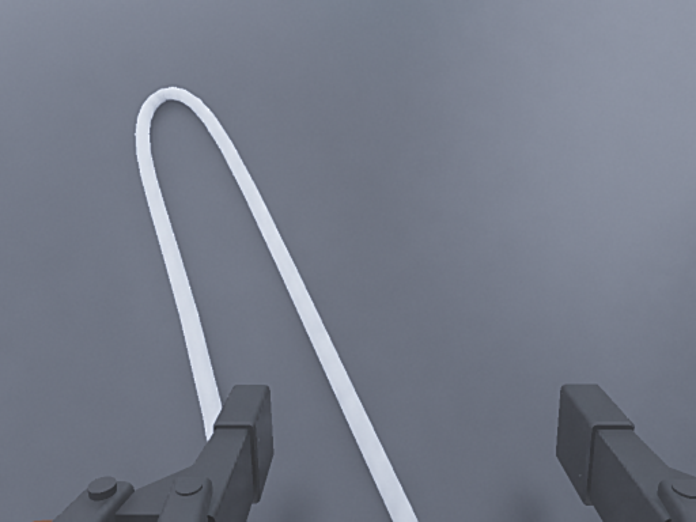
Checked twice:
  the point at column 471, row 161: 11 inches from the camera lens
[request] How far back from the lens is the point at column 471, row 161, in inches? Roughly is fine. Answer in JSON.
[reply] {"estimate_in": 11}
